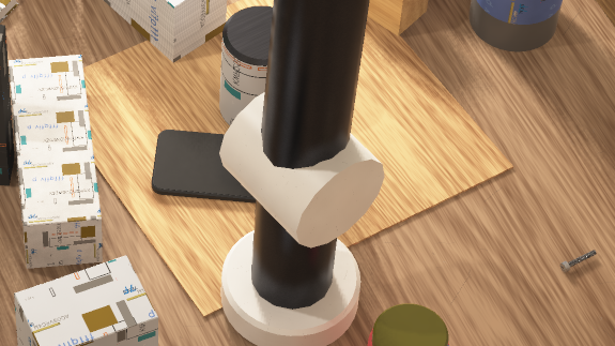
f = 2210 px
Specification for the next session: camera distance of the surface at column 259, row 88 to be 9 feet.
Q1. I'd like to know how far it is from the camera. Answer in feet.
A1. Roughly 7 feet.

